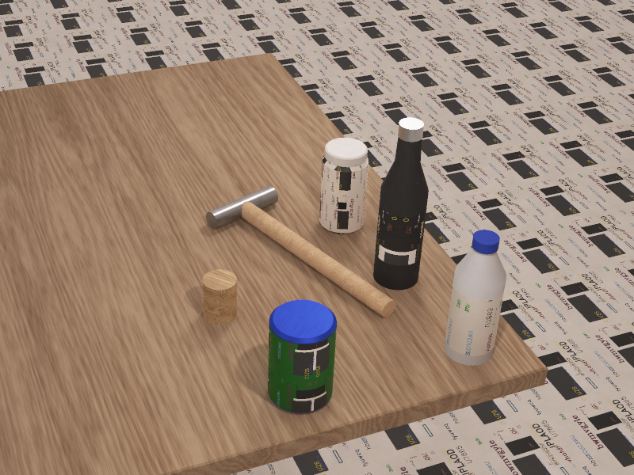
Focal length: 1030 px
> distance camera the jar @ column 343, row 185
Approx. 1400 millimetres
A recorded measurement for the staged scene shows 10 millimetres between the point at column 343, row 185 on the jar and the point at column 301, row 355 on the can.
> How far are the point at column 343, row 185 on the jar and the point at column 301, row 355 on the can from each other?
About 357 millimetres, going by the photo. Is 10 millimetres a typo?
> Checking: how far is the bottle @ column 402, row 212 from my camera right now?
Approx. 1283 millimetres
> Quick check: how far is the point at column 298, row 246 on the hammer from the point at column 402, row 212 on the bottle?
Approx. 173 millimetres
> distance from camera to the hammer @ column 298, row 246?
Approx. 1387 millimetres
